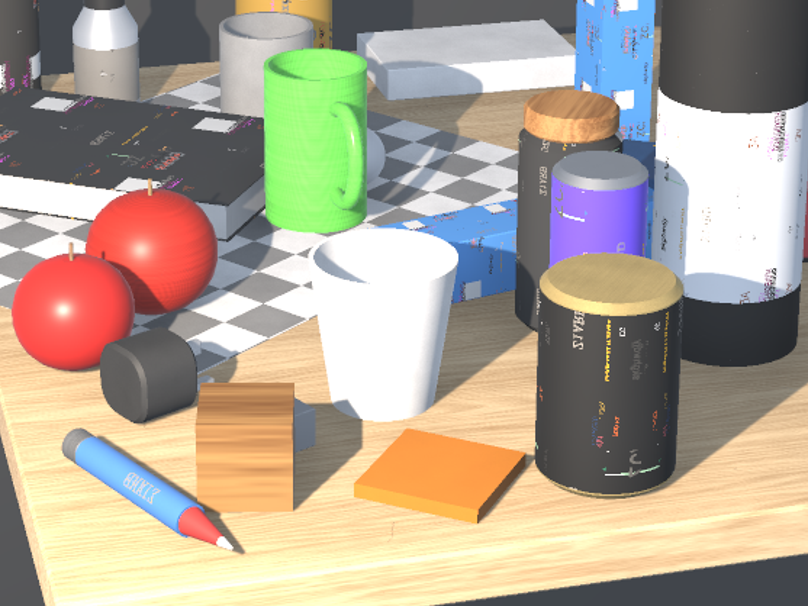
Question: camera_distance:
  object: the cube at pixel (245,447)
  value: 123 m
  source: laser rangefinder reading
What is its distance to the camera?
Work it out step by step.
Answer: 123 m can't be right, so I'll go by the picture.
Actual size ≈ 4.9 cm
Endpoints: (196, 447), (293, 447)
Size in pixels = 293 - 196 = 97 px
Focal length ≈ 2430 px
Depth = focal length · actual size / size in pixels = 2430 · 4.9 / 97 = 122.8 cm
